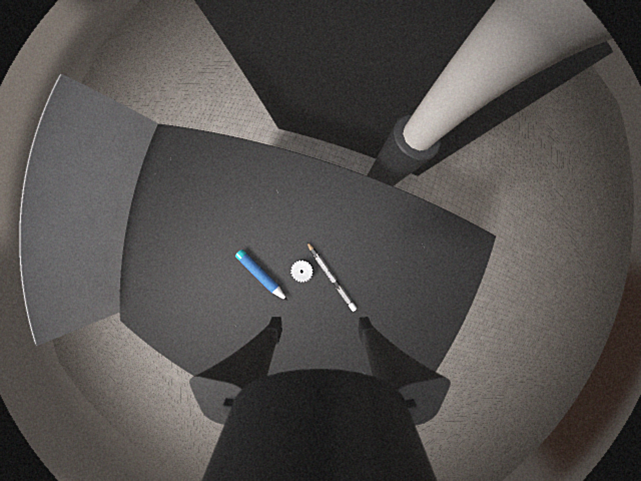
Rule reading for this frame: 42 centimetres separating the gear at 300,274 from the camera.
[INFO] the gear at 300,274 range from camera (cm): 42
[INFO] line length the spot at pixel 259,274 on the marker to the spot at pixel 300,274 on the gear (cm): 8.2
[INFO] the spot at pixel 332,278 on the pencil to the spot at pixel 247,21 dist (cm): 74.5
